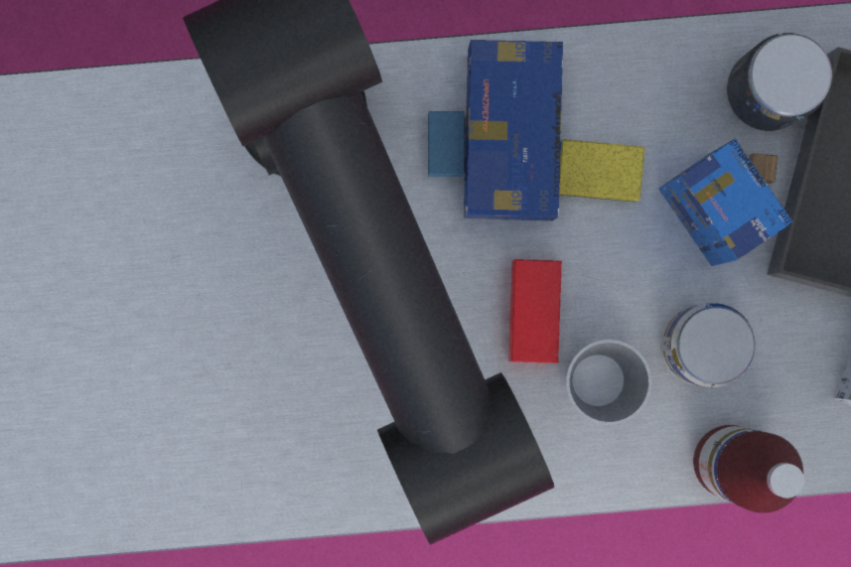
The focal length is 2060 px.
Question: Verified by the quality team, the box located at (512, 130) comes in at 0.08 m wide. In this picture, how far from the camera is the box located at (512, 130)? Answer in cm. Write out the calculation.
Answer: Physical span = 8.0 cm (from the question)
Edge pixels: (466, 129), (560, 131)
Span in pixels = sqrt((560 - 466)^2 + (131 - 129)^2) = 94 px
Depth = focal length * physical span / span in pixels = 2060 * 8.0 / 94 = 175.3 cm
